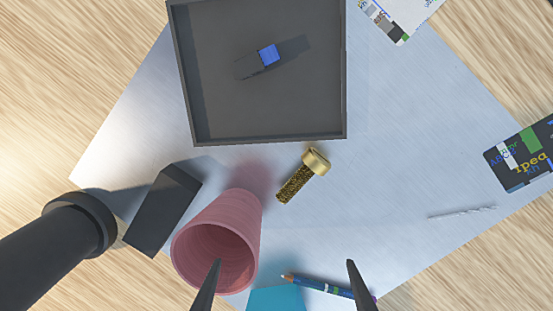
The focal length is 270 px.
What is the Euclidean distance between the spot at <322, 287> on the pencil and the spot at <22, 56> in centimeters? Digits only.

42

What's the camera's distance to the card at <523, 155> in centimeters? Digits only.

25

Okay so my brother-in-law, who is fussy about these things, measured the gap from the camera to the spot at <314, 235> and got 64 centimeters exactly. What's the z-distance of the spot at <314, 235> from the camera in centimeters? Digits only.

64

